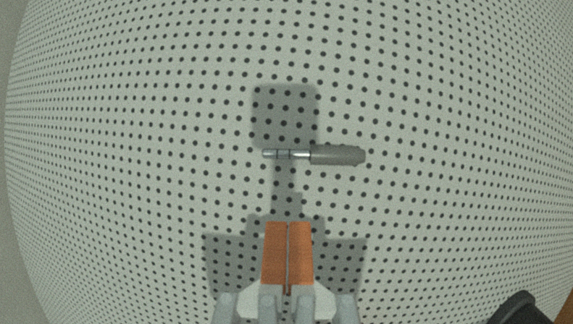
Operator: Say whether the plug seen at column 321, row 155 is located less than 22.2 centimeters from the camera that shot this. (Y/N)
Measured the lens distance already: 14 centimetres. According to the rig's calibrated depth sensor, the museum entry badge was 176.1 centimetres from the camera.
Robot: Y
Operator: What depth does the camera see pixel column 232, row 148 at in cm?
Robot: The camera is 15.6 centimeters from pixel column 232, row 148.
